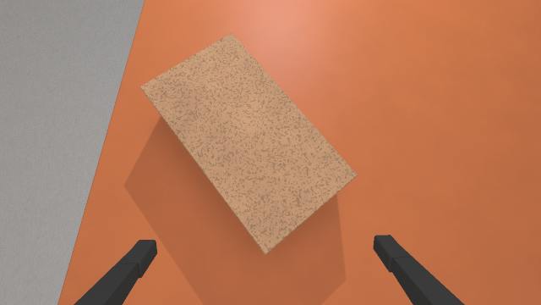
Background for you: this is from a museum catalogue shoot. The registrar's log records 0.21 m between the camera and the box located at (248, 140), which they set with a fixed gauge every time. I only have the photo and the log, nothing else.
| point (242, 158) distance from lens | 0.205 m |
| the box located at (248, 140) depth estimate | 0.21 m |
